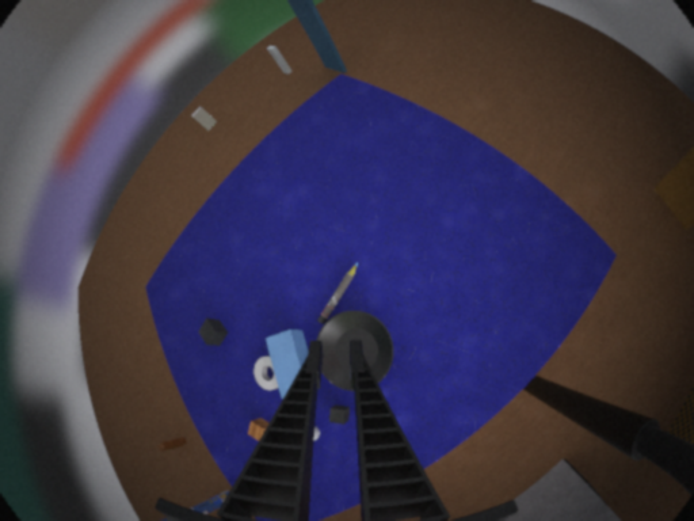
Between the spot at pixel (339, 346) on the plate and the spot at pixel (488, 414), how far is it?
The vector from the spot at pixel (339, 346) on the plate to the spot at pixel (488, 414) has a length of 292 mm.
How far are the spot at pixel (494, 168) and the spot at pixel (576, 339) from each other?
The Euclidean distance from the spot at pixel (494, 168) to the spot at pixel (576, 339) measures 1118 mm.
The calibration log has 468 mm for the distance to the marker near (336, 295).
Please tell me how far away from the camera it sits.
The marker near (336, 295) is at a depth of 468 mm.
